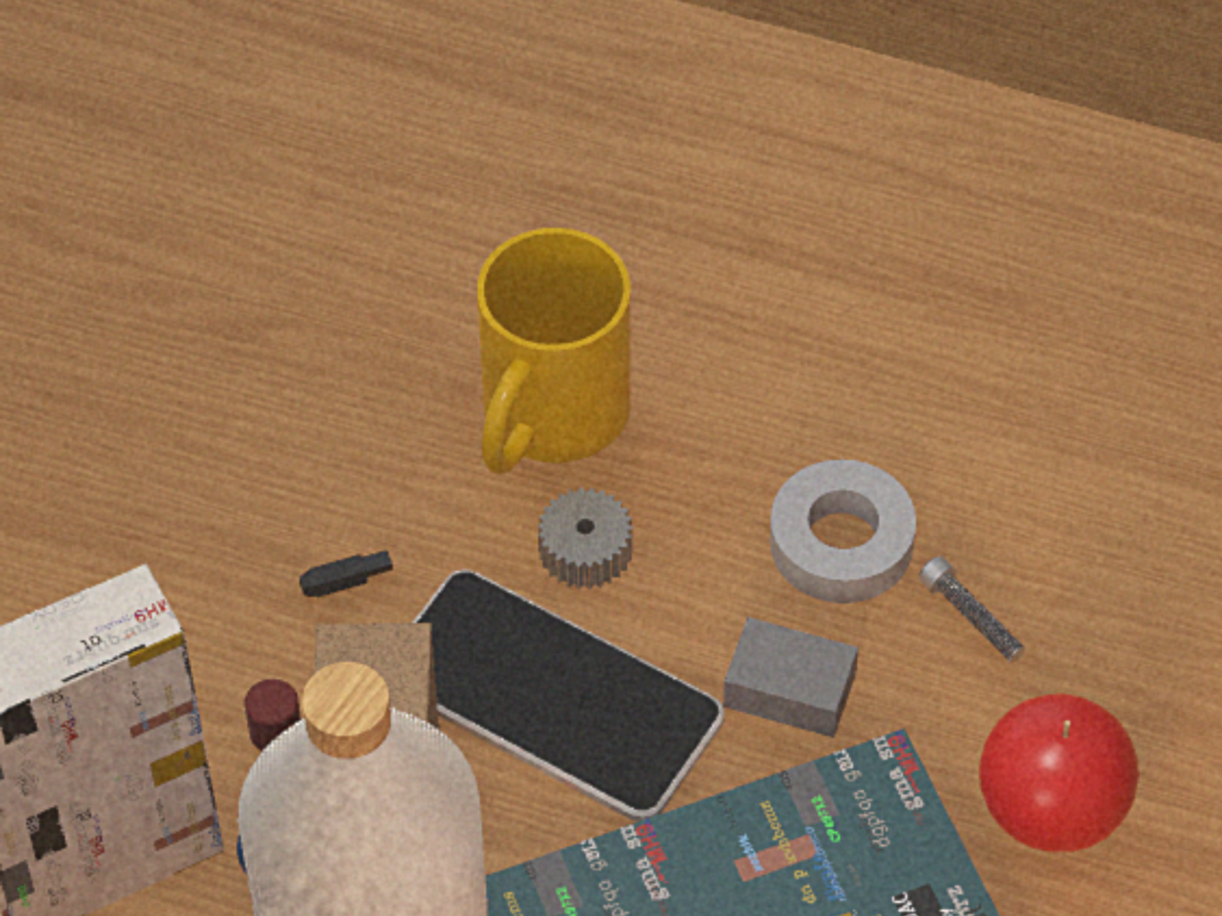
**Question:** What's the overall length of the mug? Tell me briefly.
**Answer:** 0.11 m or so.

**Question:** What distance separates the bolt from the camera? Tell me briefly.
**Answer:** 1.75 m, roughly.

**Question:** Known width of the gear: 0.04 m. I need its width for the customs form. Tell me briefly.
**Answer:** Using the given value, 0.04 m.

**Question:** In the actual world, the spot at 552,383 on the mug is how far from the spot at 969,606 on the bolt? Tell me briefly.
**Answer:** Straight line: 0.21 m.

